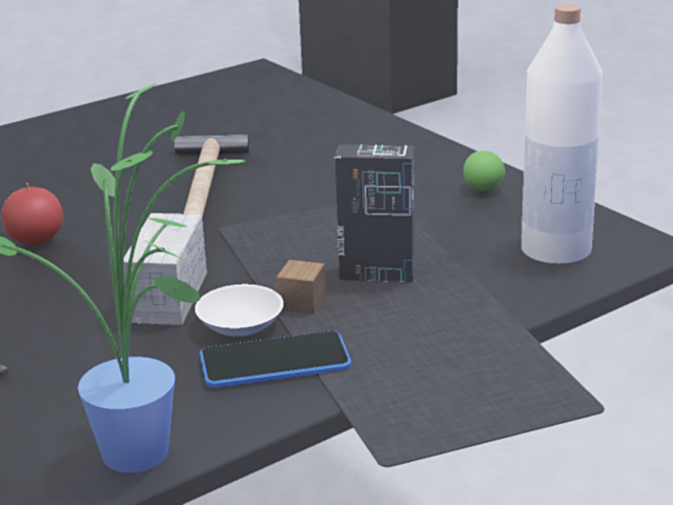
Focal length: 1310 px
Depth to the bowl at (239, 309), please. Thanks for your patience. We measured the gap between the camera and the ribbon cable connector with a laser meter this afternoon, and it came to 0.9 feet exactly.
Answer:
5 feet.
